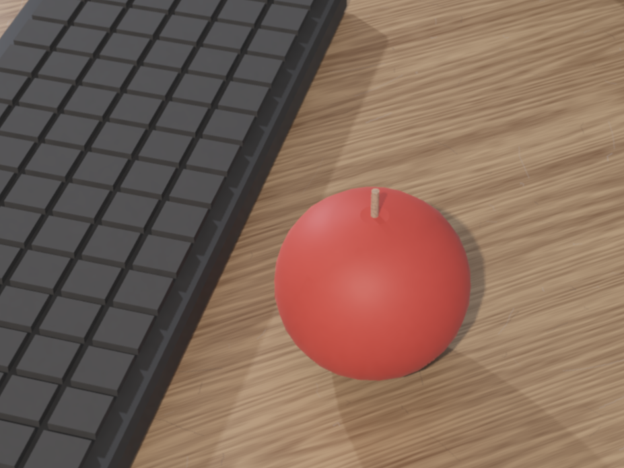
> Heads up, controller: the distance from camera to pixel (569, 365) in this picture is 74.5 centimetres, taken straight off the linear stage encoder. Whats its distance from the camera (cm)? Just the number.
74.5
